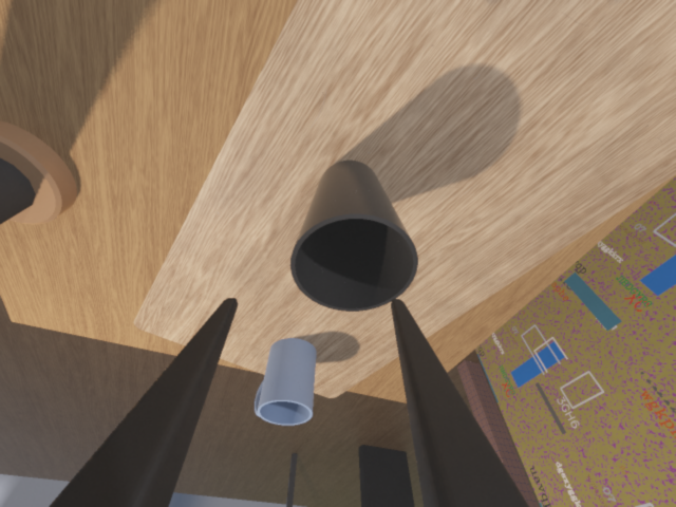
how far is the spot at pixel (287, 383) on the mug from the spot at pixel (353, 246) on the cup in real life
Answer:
21.3 centimeters
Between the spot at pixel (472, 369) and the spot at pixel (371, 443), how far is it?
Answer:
132 centimeters
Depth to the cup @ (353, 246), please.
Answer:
26.1 centimeters
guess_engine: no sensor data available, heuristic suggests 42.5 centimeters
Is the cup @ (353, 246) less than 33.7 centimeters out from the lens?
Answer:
Yep
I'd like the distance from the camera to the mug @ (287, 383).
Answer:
36.8 centimeters
